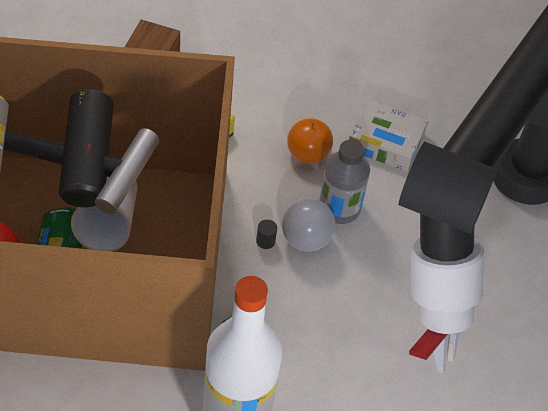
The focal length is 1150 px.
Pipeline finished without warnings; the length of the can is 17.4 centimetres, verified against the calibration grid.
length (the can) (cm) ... 17.4
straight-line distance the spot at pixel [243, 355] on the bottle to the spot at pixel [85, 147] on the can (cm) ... 41.1
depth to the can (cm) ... 161.8
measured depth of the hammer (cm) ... 165.9
